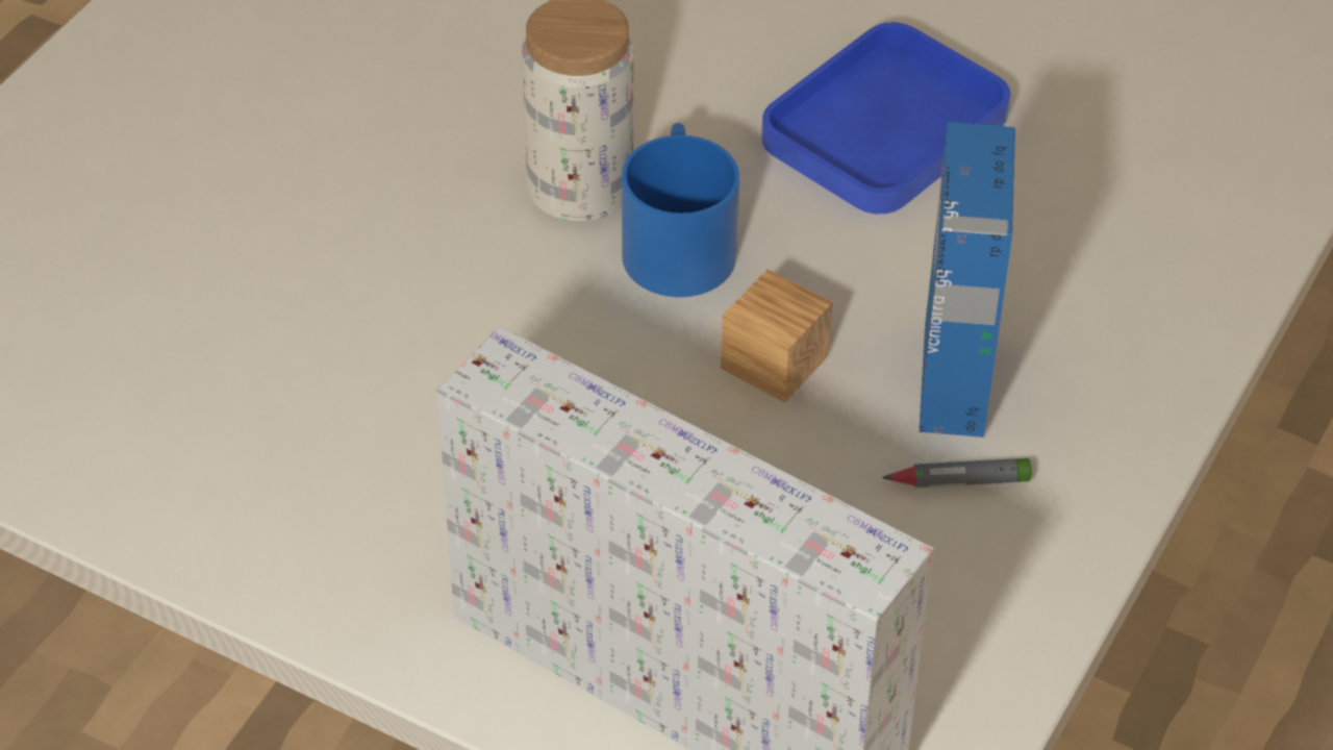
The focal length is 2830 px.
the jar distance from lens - 1.88 m
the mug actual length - 0.12 m
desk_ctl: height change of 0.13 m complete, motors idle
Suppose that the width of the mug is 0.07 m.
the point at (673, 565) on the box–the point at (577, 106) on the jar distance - 0.4 m
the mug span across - 0.07 m
